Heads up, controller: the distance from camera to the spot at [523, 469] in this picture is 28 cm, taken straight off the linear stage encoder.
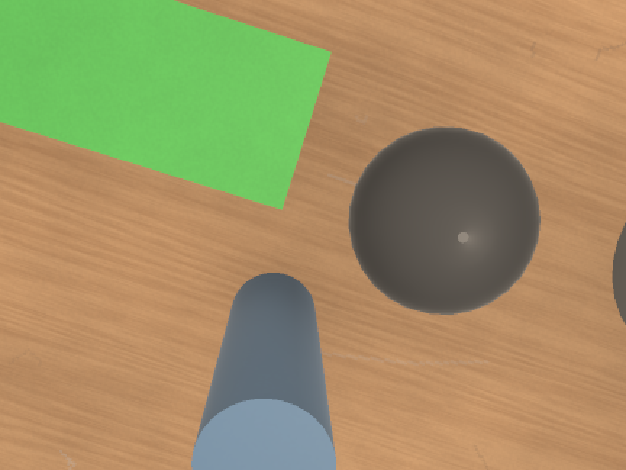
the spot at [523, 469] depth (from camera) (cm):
28
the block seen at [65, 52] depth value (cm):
22.7
